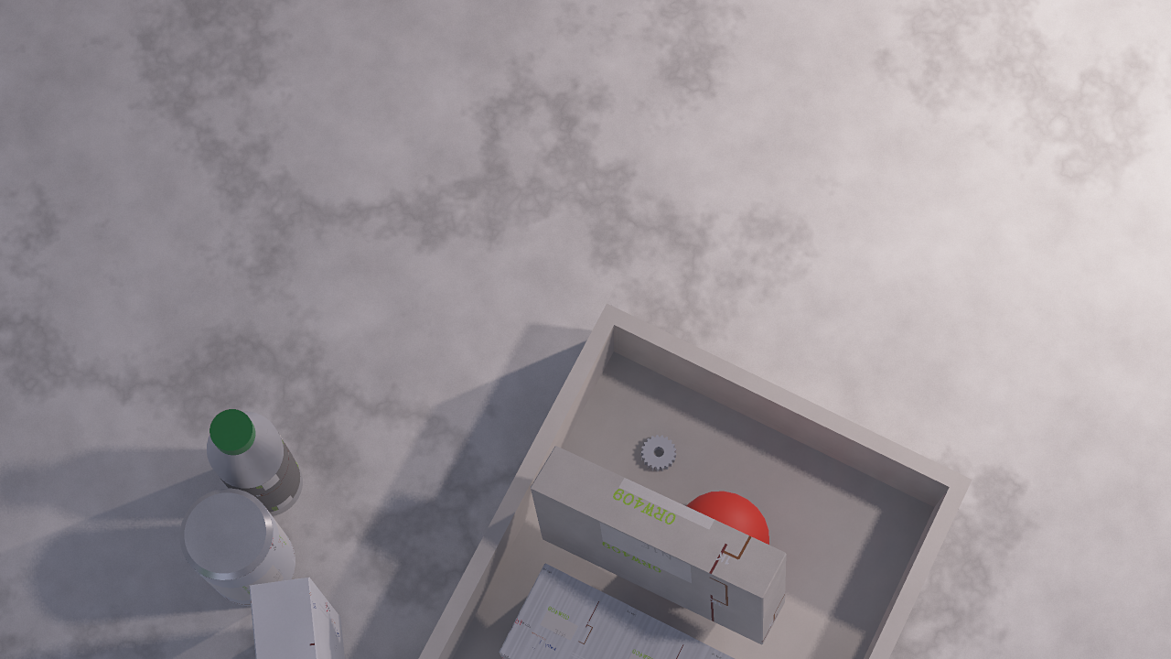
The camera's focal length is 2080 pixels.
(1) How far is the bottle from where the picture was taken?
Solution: 147 cm
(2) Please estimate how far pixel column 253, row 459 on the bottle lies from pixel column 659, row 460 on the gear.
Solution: 32 cm
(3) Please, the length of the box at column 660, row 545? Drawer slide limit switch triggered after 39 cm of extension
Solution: 19 cm
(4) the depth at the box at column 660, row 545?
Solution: 142 cm
